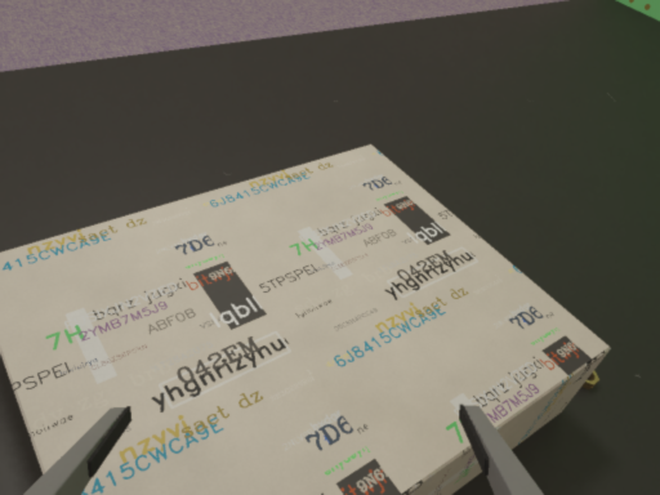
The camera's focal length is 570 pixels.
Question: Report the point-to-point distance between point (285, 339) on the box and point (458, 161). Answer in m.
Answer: ~0.26 m

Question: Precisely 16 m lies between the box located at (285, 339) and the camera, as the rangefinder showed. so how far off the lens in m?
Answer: 16 m can't be right. It looks like about 0.22 m.

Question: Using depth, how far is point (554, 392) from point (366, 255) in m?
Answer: ~0.1 m

